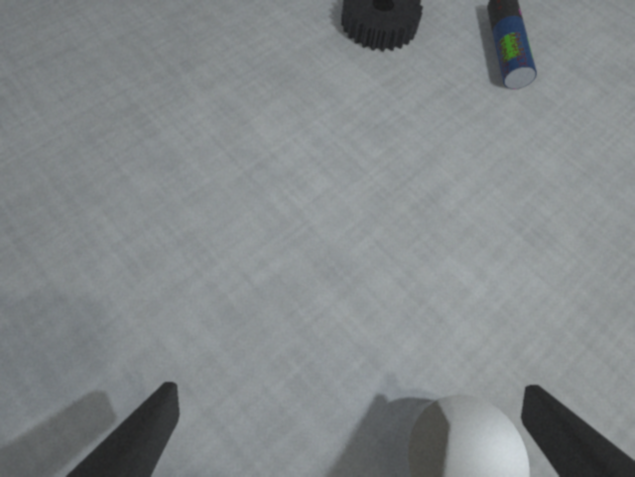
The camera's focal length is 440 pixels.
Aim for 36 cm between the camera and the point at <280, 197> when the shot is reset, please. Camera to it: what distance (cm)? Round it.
The z-distance from the camera to the point at <280, 197> is 23 cm.
